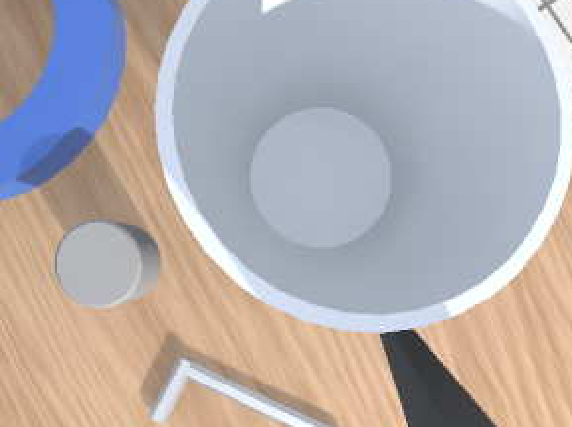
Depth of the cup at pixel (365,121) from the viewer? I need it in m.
about 0.21 meters

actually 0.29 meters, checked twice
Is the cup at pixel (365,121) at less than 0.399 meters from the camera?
yep

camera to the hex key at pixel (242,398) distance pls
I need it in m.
about 0.28 meters

